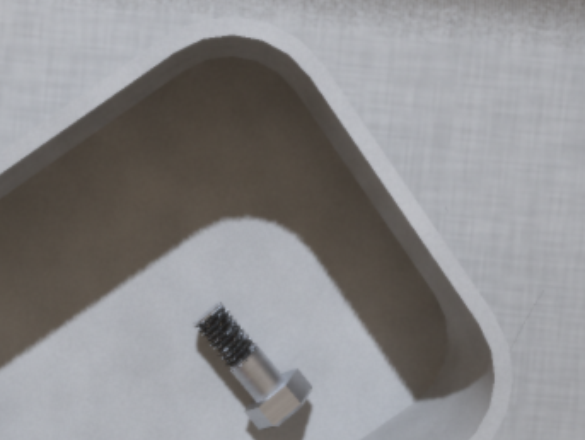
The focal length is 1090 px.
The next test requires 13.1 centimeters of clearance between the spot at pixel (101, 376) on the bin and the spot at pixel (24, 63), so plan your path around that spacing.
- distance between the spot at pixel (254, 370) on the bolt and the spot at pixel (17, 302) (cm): 7.9
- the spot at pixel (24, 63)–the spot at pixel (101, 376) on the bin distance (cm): 10.2
